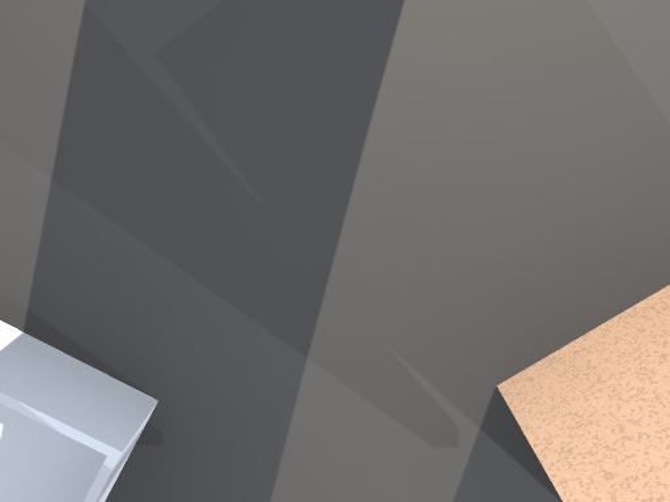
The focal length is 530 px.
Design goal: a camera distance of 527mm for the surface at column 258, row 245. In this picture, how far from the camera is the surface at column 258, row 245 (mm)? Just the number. 135
